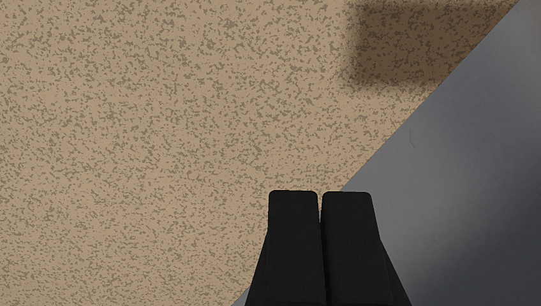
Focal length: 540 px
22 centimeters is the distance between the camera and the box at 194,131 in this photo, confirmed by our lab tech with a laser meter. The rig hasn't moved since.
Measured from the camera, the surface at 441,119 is 33 centimeters away.
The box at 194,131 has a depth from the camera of 22 centimeters.
